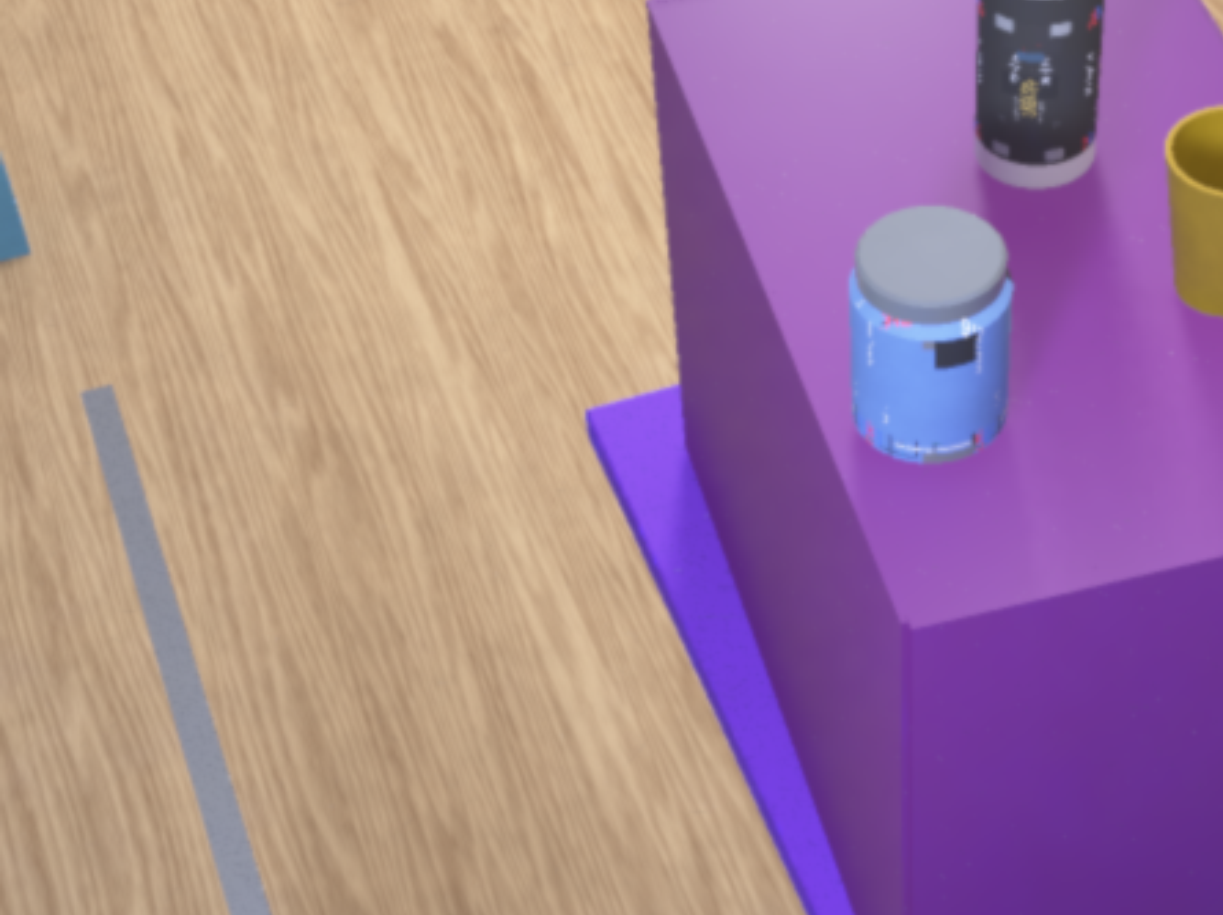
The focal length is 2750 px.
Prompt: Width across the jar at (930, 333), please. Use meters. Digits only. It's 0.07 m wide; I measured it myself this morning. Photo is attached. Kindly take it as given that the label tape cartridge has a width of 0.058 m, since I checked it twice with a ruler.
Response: 0.07

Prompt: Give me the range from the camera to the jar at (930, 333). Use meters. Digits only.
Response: 1.19

